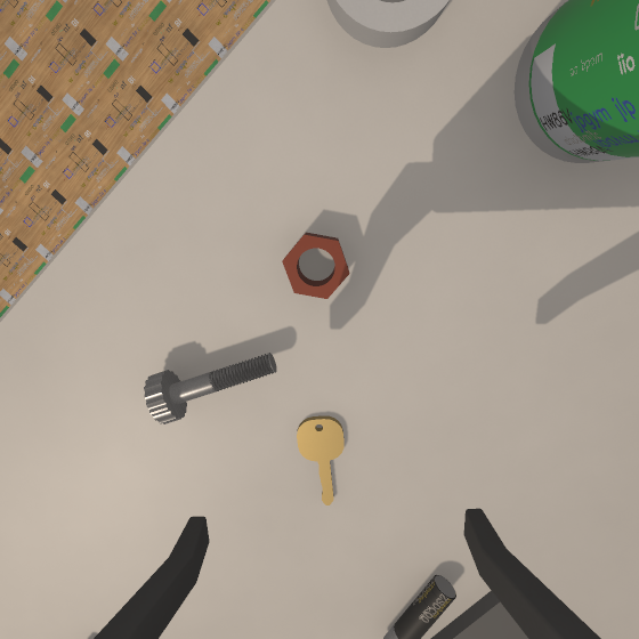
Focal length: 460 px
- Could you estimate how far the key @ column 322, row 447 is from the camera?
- Roughly 232 mm.
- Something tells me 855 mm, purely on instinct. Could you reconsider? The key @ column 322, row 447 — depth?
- Roughly 232 mm.
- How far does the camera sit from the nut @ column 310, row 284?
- Roughly 202 mm.
